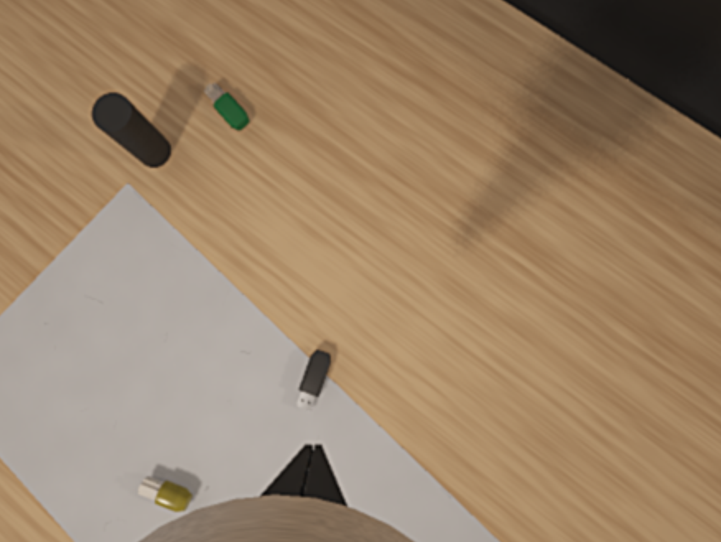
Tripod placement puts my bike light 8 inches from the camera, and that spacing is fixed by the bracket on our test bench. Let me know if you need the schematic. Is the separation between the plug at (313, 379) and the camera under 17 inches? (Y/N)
Y
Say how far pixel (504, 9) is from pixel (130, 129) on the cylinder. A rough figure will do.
Roughly 12 inches
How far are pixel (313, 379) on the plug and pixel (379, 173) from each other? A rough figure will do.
Roughly 7 inches
